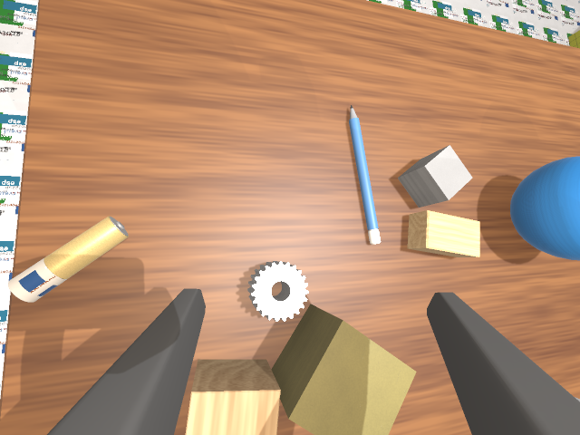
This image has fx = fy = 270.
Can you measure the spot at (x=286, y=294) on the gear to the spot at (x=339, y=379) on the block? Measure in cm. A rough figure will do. 5
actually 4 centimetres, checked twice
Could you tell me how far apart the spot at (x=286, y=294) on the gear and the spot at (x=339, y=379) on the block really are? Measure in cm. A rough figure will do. 4
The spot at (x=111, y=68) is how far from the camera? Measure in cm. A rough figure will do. 13
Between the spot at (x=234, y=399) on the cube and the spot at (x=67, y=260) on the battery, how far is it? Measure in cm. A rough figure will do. 8
